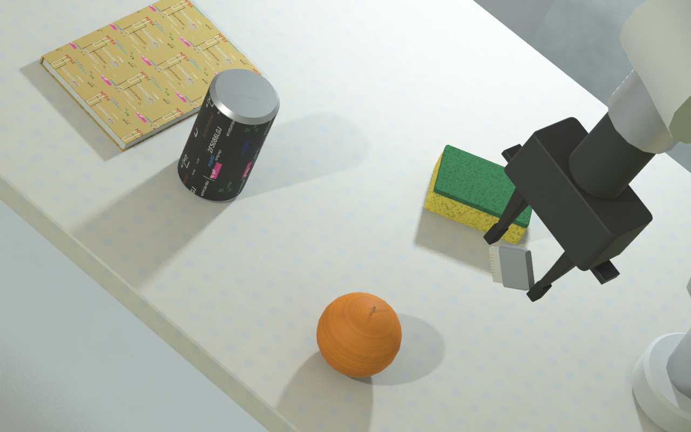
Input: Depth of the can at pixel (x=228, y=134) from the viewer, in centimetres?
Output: 202 cm
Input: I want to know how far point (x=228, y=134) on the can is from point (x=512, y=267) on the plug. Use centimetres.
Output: 35 cm
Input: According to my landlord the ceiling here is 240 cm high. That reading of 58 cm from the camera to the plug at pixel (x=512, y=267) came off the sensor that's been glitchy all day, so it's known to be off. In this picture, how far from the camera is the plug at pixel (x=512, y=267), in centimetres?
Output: 179 cm
